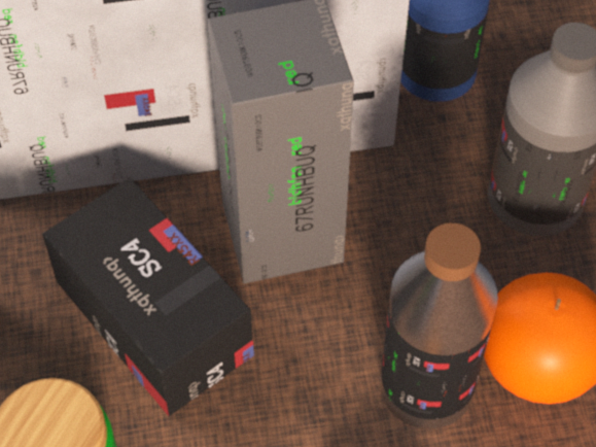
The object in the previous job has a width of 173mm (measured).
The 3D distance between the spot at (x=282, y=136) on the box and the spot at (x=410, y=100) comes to 243mm.
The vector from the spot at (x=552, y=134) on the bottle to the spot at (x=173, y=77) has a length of 249mm.
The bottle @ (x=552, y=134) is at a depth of 861mm.
